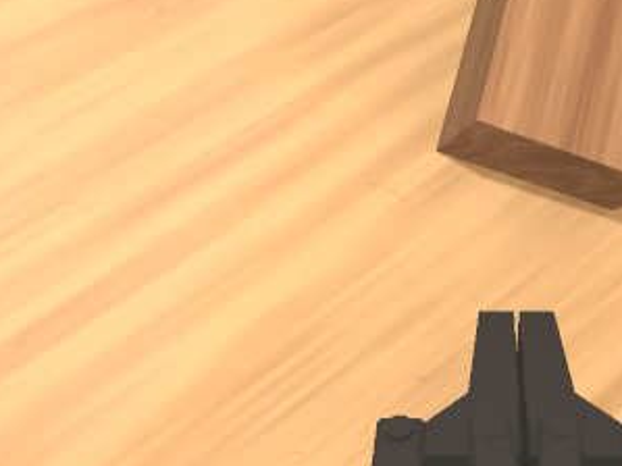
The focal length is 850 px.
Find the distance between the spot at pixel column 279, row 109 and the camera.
About 18.4 cm.
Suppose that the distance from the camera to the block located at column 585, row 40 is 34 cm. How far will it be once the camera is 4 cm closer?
30 cm.
